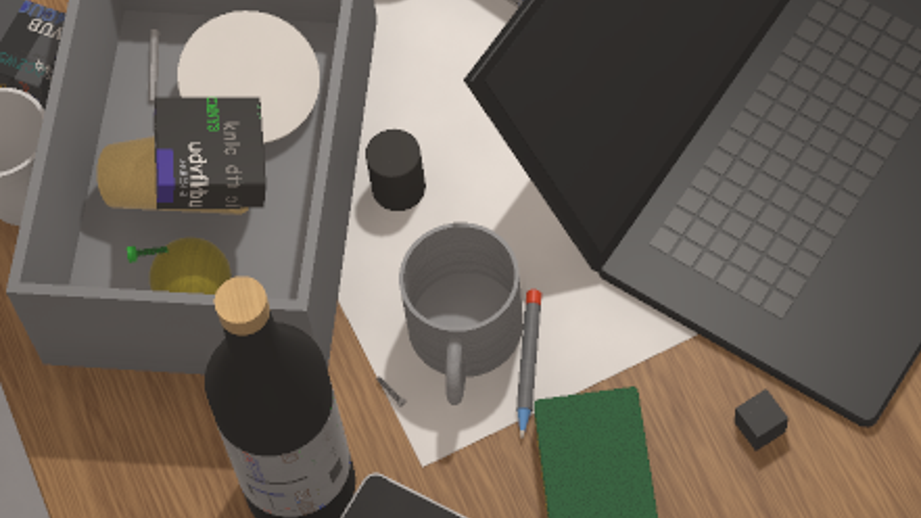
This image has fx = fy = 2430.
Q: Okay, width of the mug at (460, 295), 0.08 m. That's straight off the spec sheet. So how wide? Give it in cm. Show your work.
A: True size ≈ 8.0 cm, as given
Answer: 8.0 cm
